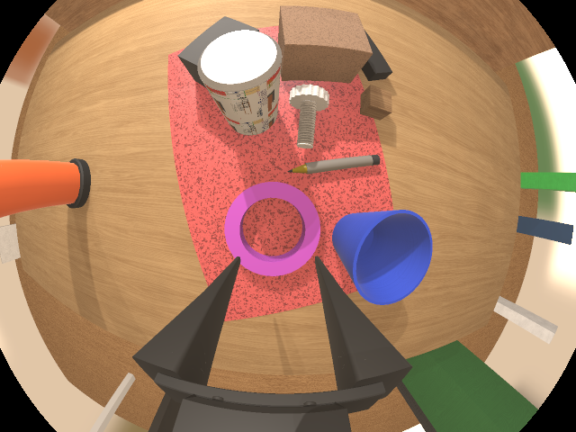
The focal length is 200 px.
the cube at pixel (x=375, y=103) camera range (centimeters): 20.6
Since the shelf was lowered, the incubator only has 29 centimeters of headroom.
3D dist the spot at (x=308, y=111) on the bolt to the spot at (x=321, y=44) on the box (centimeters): 8.1
